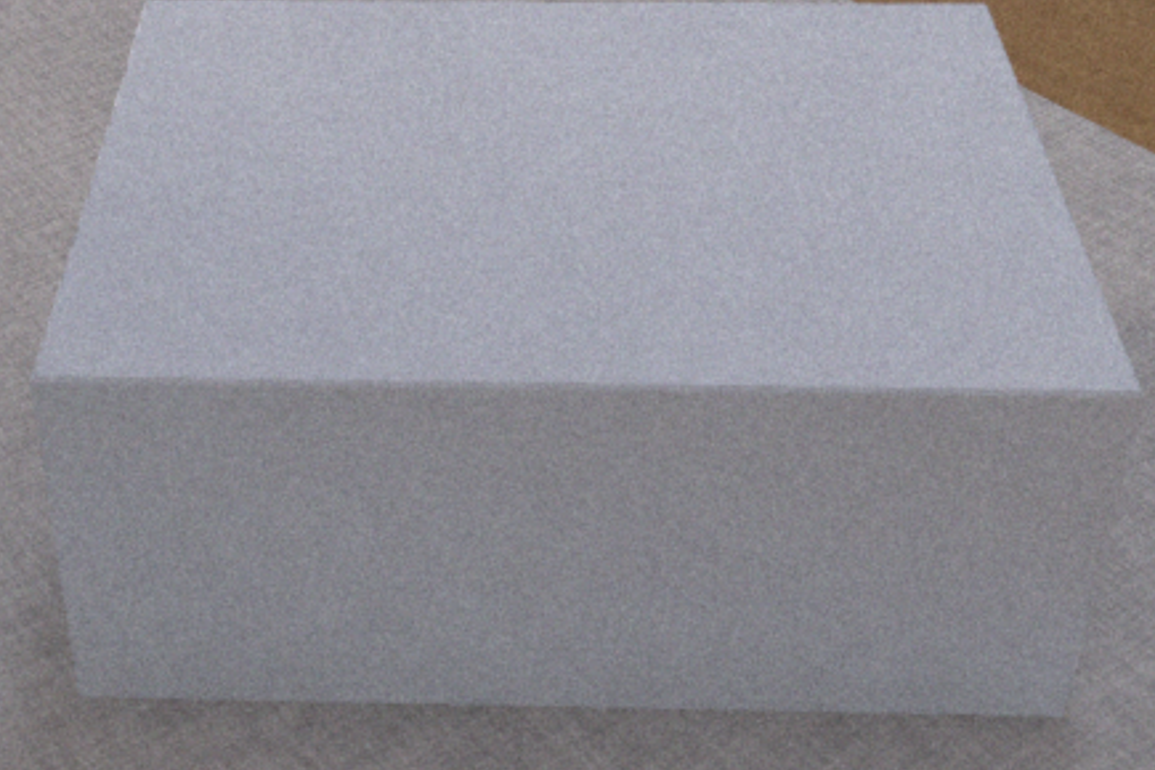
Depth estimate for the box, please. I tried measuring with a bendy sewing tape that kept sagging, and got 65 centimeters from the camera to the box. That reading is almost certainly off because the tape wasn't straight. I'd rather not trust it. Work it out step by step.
Physical size ≈ 18.0 cm
Edge pixels: (44, 341), (1130, 363)
Size in pixels = √((1130 - 44)² + (363 - 341)²) = 1086 px
Focal length ≈ 2040 px
Distance from the camera = focal length · physical size / size in pixels = 2040 · 18.0 / 1086 = 33.8 cm
